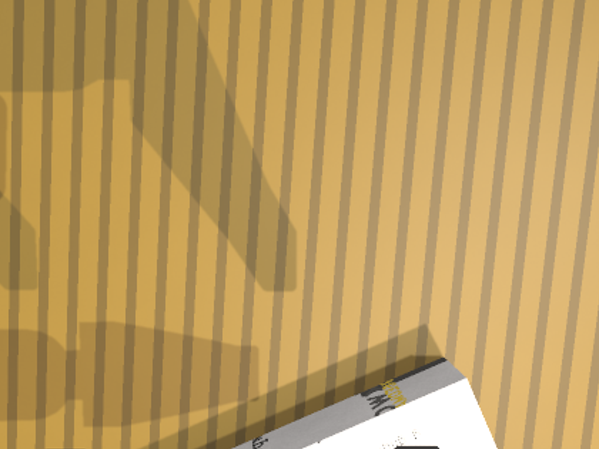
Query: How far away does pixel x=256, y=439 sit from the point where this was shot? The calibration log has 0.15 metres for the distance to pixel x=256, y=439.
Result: 0.15 metres.
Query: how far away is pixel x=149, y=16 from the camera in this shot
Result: 0.141 metres.
